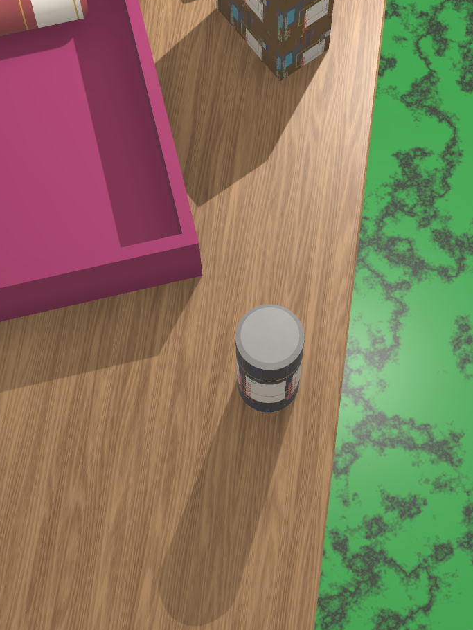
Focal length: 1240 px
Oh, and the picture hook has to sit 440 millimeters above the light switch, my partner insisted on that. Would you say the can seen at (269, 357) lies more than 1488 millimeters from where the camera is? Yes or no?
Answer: No.
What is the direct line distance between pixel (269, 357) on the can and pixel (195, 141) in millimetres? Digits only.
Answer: 293
